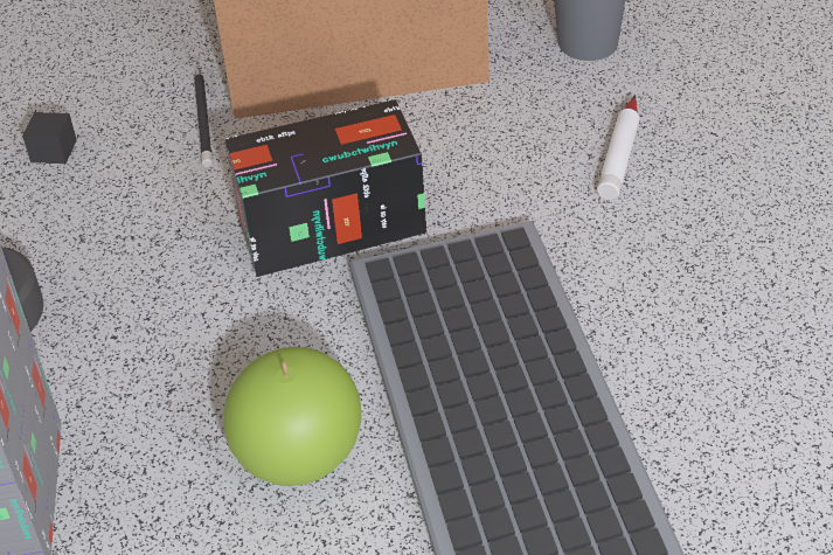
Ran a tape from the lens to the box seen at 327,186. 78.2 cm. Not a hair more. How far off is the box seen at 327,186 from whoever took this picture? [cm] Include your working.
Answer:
Depth ≈ 78.2 cm (from the question)
Answer: 78.2 cm
